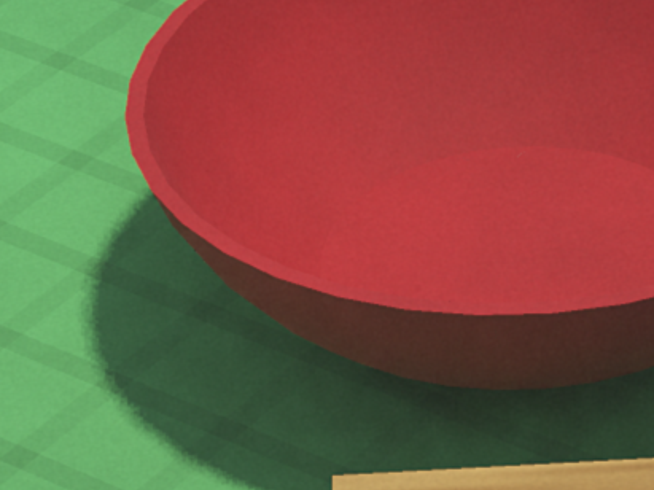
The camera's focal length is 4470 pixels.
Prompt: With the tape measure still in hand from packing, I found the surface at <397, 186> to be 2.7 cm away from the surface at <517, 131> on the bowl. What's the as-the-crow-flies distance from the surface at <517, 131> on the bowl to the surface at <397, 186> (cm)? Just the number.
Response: 2.7

